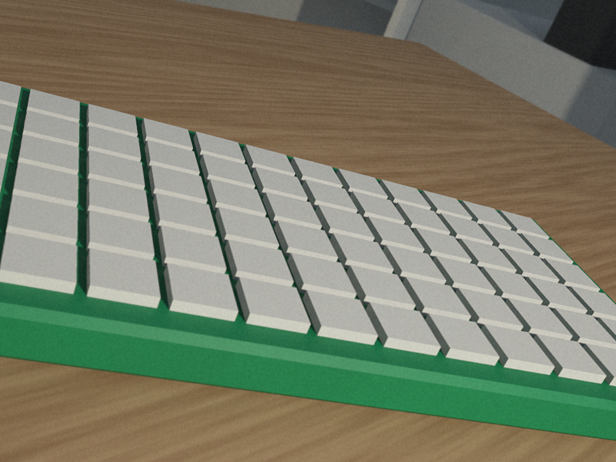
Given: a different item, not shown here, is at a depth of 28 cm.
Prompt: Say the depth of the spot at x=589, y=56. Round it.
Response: 171 cm

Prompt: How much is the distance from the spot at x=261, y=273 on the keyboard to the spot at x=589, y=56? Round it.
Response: 167 cm

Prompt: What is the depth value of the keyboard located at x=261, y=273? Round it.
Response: 21 cm

